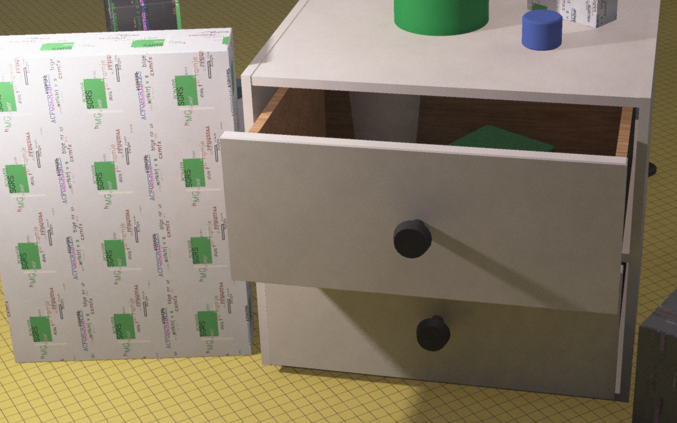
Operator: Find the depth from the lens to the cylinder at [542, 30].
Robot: 110.7 cm
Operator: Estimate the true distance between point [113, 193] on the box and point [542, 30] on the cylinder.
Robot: 37.4 cm
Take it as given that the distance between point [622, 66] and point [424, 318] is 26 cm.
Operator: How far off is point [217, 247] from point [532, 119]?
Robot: 30.6 cm
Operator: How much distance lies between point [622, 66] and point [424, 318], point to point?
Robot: 26 cm
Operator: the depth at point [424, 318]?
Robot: 115.9 cm
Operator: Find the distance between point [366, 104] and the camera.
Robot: 120.8 cm
